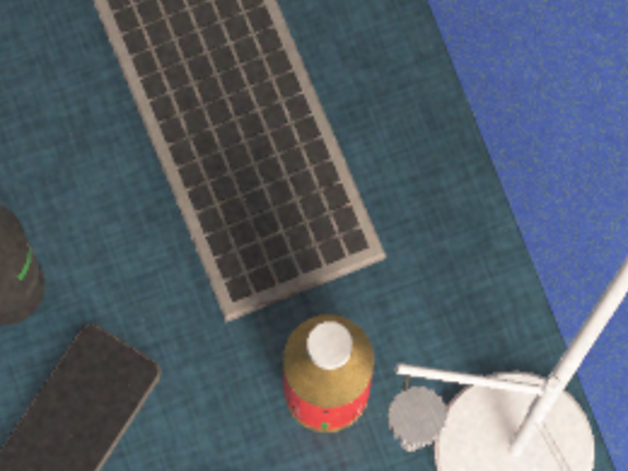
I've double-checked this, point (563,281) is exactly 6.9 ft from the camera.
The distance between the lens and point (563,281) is 6.9 ft.
